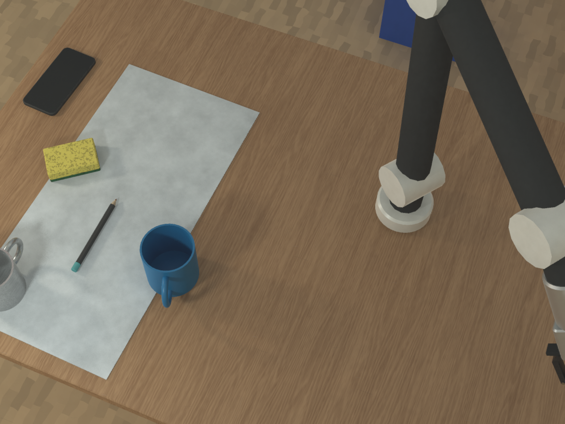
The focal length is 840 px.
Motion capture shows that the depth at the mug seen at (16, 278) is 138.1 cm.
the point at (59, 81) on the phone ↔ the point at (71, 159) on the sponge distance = 20.5 cm.
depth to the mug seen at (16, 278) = 138.1 cm.
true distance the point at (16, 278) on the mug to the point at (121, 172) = 28.8 cm.
